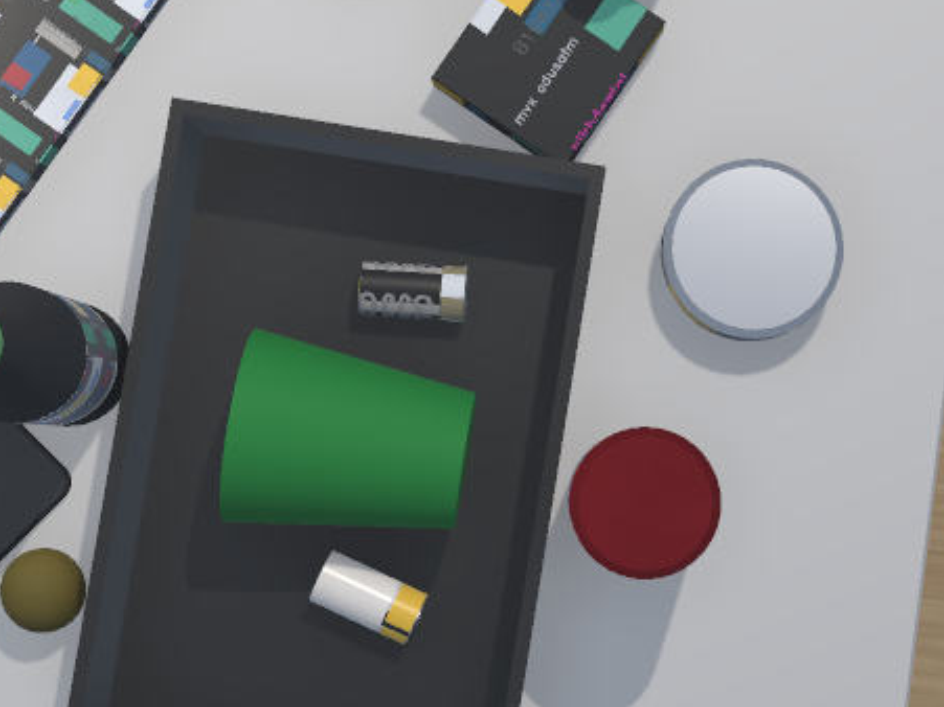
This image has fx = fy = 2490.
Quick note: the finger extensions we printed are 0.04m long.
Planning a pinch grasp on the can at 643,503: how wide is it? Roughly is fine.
0.07m.
